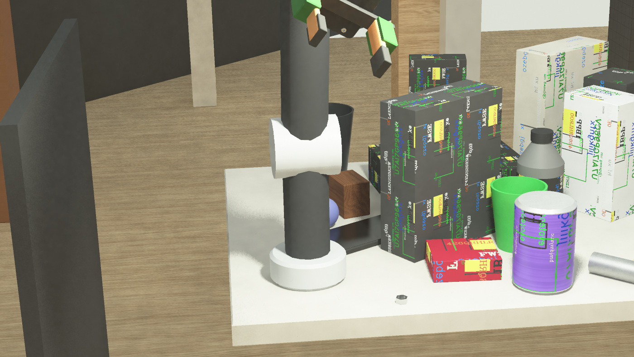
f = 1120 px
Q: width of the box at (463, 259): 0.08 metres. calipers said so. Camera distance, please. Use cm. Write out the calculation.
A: True size ~ 8.0 cm (from the question)
Edge pixels: (426, 261), (501, 258)
Apparent size = sqrt((501 - 426)**2 + (261 - 258)**2) = 75 px
Depth = focal length * true size / apparent size = 1120 * 8.0 / 75 = 119.5 cm
